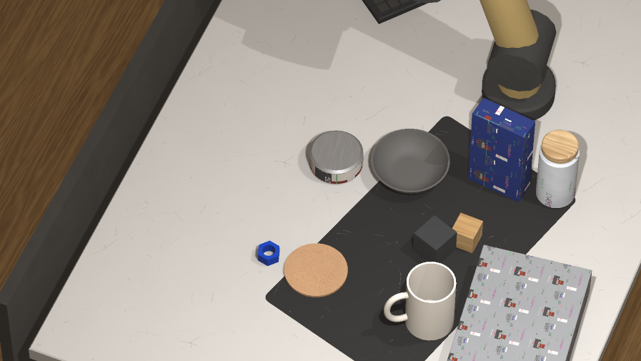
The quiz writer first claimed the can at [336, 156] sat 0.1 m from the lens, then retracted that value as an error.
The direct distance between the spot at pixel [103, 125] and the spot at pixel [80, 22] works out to 1.43 m.
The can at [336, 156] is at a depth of 5.4 m.
